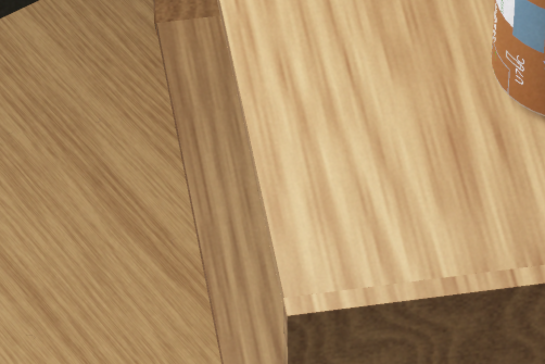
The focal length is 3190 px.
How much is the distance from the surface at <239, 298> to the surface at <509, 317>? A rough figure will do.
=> Around 0.4 m.
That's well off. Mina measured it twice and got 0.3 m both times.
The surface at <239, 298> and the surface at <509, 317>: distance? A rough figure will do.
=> 0.3 m.
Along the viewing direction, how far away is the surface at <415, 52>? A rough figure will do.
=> Around 1.1 m.
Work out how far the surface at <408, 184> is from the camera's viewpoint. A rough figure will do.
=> Around 1.1 m.
